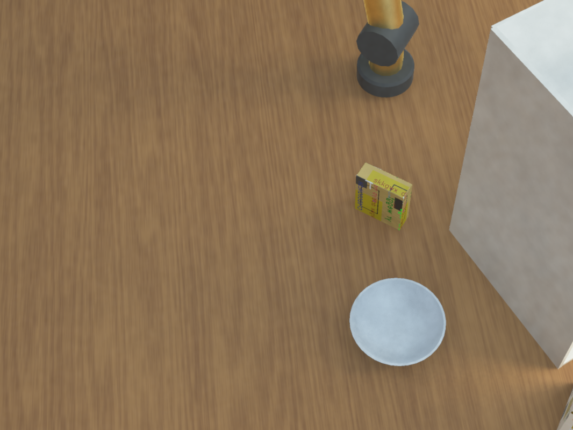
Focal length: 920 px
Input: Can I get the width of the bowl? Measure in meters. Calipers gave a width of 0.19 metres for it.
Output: 0.19 metres.
